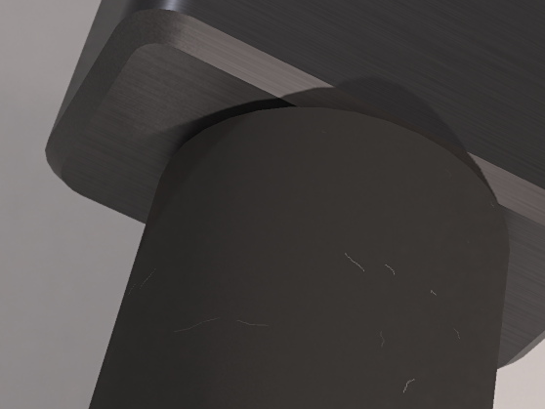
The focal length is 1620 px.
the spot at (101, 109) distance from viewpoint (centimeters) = 29
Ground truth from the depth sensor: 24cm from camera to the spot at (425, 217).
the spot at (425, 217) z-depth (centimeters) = 24
